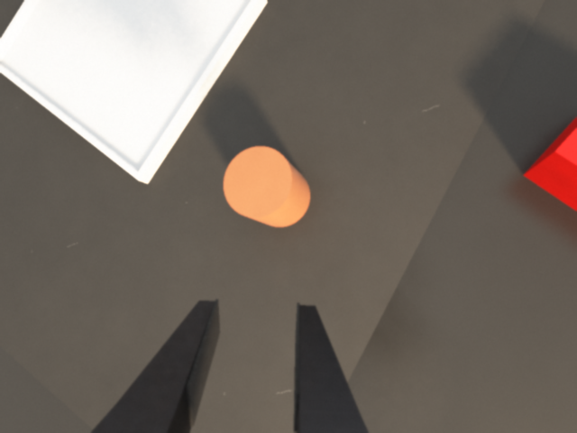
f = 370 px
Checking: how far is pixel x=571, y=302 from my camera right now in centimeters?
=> 19.4 cm
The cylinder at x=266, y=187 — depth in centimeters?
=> 20.1 cm
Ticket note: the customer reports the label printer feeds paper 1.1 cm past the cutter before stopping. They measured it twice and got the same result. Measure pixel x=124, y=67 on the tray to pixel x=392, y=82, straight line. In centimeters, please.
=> 20.7 cm
